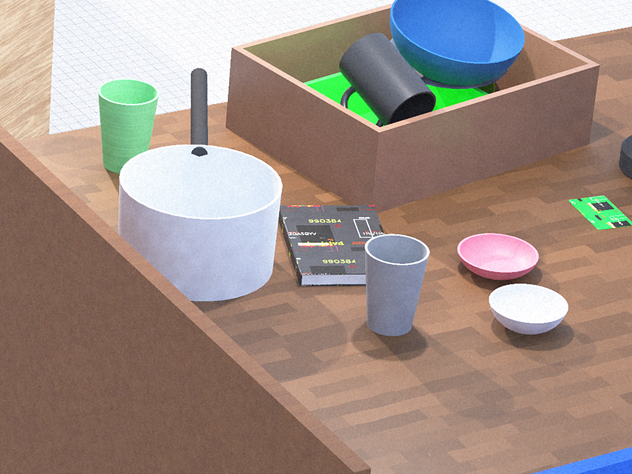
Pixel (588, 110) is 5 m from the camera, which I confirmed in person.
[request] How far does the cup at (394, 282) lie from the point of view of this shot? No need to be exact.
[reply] approx. 4.4 m
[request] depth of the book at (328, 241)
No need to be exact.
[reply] approx. 4.6 m
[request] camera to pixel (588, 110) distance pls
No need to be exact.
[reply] 5 m
